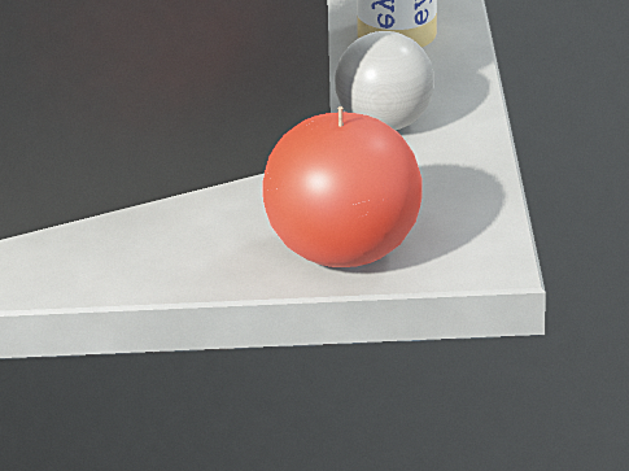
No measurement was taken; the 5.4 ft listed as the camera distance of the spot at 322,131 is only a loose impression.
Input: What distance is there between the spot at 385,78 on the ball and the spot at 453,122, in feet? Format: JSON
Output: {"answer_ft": 0.2}
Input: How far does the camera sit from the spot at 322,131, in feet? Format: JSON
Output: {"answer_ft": 4.4}
